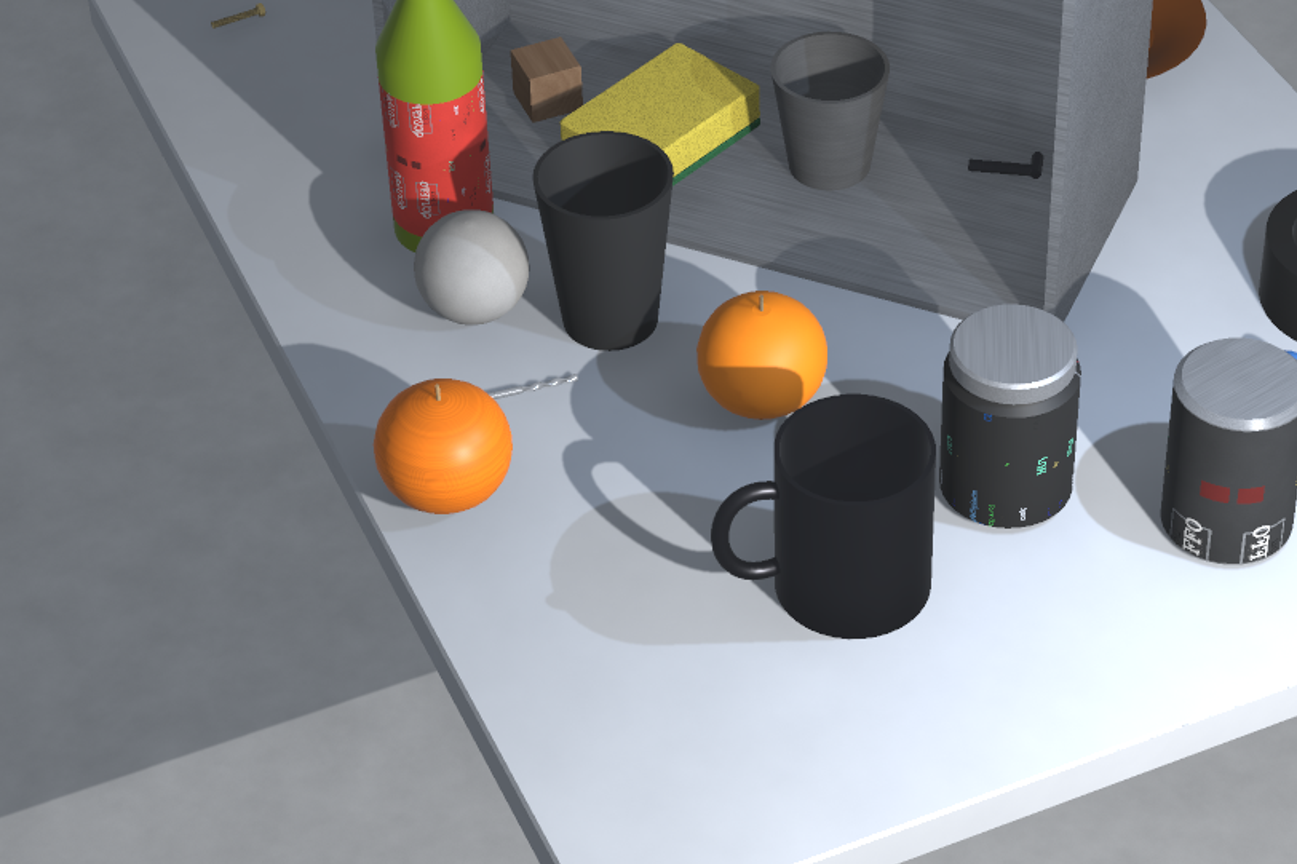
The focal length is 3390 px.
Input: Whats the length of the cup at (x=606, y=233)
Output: 13 cm.
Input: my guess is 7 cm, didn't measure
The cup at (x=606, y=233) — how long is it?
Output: 13 cm.
